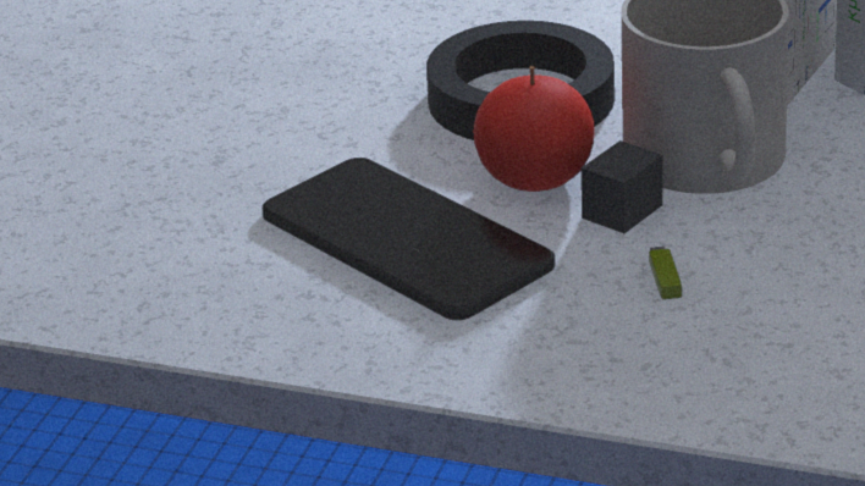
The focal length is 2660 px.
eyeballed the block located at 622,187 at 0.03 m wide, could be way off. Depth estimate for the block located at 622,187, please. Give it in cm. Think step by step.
Actual span ≈ 4.4 cm
Edges: (582, 187), (663, 185)
Apparent span = sqrt((663 - 582)^2 + (187 - 185)^2) = 81 px
Distance from the camera = focal length * actual span / apparent span = 2660 * 4.4 / 81 = 144.5 cm
